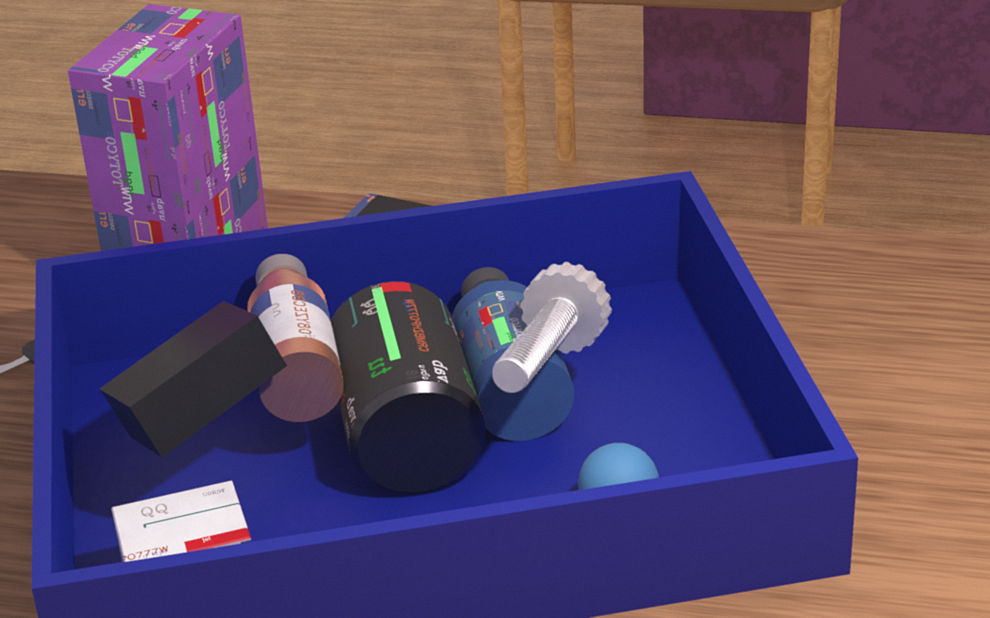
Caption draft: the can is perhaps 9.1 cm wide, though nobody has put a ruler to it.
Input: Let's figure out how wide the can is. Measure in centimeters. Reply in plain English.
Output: Approximately 7.2 cm.
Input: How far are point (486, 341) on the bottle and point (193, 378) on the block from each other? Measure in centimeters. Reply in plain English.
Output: It comes to 17.6 cm.
